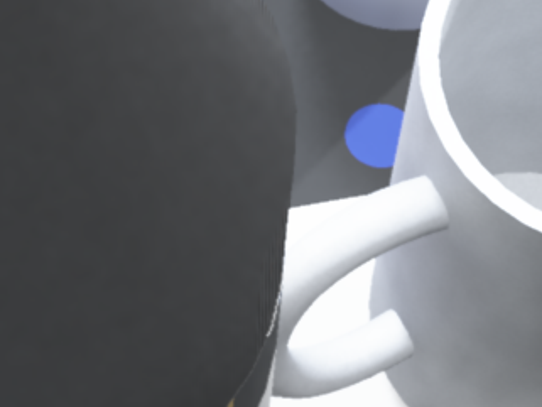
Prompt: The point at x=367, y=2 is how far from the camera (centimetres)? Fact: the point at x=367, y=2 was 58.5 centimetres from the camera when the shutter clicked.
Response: 58.5 centimetres

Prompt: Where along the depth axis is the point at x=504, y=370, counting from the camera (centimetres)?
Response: 48.8 centimetres

